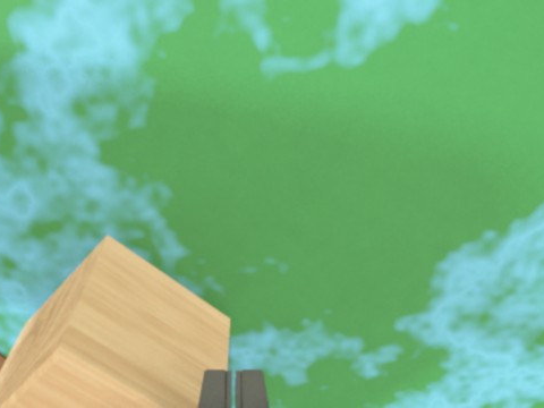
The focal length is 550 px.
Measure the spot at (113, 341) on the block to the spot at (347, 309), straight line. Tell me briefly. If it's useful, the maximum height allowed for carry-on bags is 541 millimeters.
~66 millimeters
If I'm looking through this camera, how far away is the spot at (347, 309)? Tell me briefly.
152 millimeters or so.
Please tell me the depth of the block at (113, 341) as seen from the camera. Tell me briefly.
Close to 114 millimeters.
